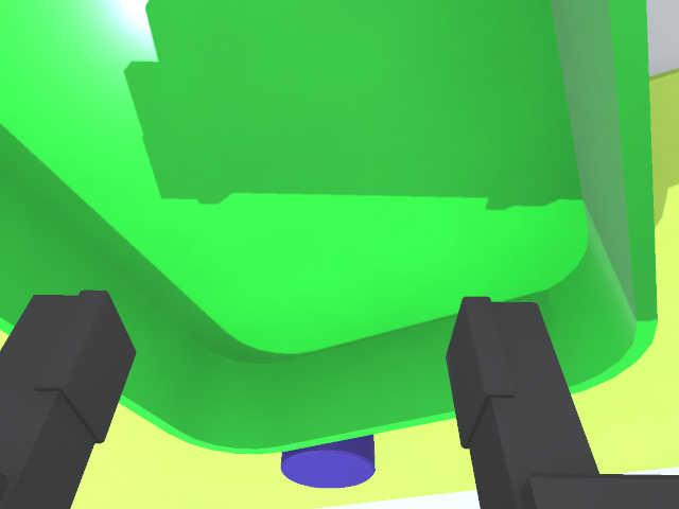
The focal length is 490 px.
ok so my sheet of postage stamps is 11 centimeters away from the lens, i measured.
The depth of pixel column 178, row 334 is 17 centimeters.
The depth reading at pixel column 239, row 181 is 13 centimeters.
